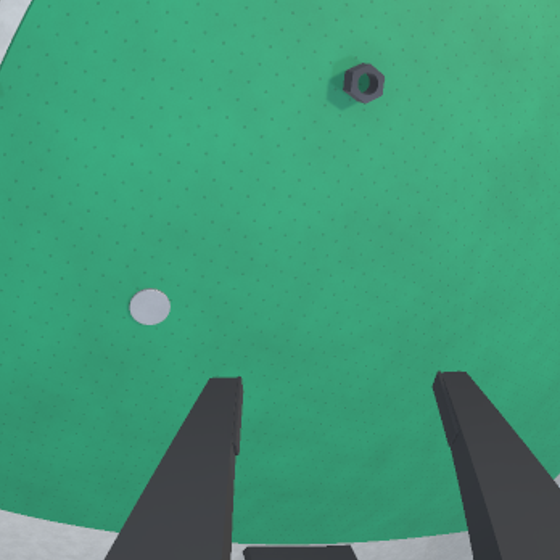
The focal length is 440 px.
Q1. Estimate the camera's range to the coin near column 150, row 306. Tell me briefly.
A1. 250 mm.

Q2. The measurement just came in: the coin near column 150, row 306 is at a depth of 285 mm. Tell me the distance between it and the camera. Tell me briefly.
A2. 285 mm.

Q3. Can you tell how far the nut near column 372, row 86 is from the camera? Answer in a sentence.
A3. That's 253 mm.

